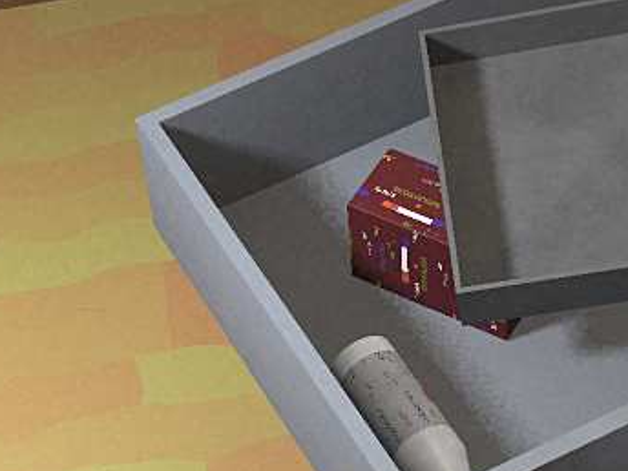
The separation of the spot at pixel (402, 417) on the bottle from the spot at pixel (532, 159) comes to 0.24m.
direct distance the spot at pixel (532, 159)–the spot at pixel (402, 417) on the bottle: 0.24m
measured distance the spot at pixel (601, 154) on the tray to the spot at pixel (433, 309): 0.18m
